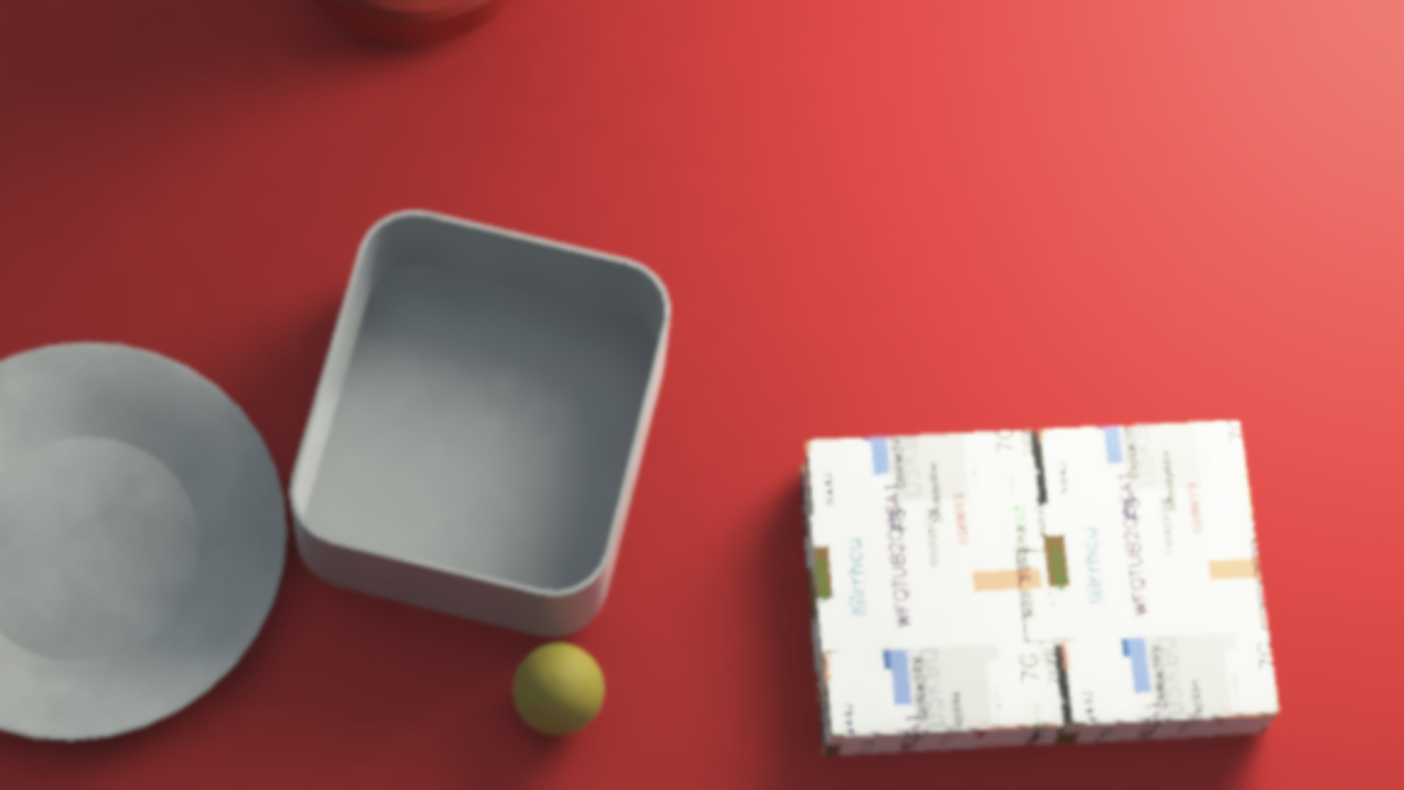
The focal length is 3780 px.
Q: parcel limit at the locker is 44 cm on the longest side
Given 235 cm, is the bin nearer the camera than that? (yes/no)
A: yes
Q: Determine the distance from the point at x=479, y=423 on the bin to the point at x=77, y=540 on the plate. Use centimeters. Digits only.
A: 20
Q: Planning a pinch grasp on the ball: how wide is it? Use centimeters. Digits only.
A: 4
